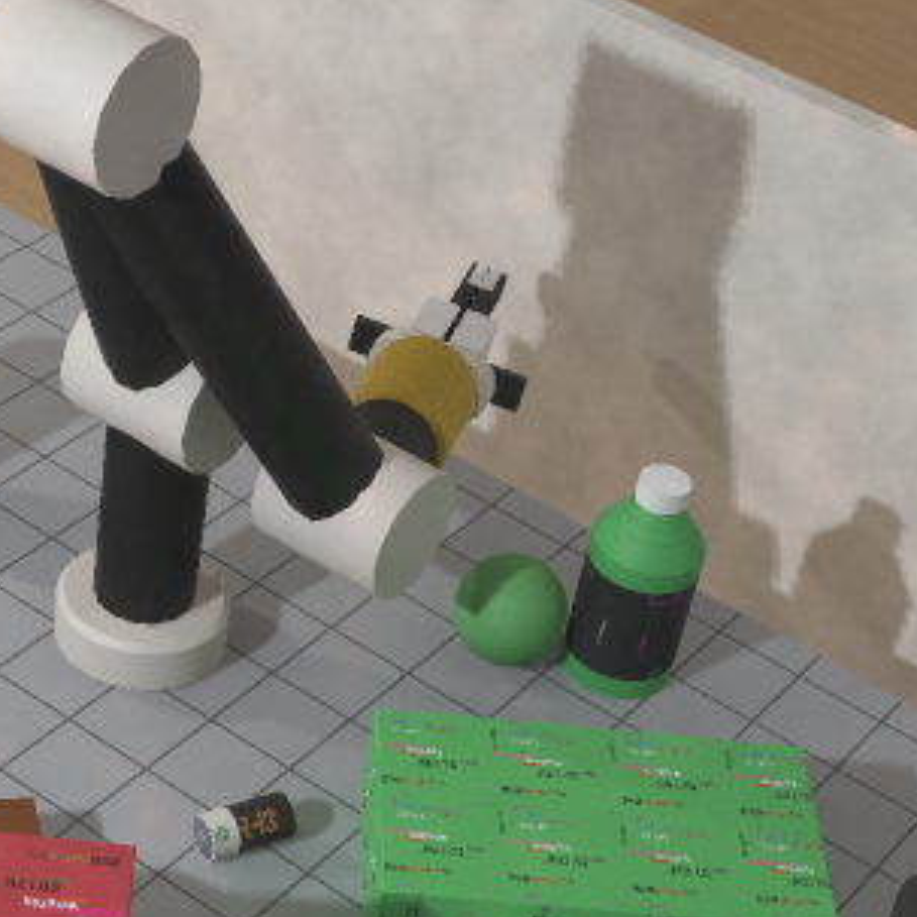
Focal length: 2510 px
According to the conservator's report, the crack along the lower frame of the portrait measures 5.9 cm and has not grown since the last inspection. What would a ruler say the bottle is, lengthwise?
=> About 14 cm.
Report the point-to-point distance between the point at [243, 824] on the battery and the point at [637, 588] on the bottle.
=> About 27 cm.
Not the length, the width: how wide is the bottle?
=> About 6 cm.
